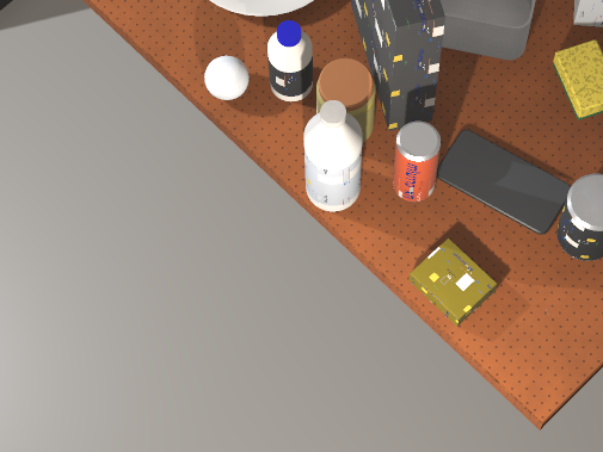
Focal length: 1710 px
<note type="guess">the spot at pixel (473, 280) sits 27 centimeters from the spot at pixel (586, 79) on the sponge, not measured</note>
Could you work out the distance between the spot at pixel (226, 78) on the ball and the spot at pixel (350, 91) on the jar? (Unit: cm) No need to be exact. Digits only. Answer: 18
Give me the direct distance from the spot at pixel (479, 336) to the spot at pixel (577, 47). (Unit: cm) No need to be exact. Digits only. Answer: 40
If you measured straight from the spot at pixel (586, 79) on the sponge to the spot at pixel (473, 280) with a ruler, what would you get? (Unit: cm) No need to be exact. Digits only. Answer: 31
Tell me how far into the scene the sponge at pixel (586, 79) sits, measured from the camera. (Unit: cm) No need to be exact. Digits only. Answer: 217
